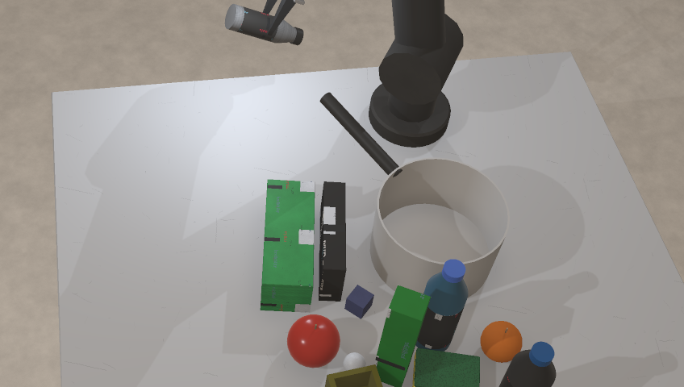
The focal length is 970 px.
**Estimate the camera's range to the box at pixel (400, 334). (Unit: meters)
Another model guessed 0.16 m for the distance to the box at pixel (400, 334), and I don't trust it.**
1.27 metres

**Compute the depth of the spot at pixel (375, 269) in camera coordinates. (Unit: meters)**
1.5 metres

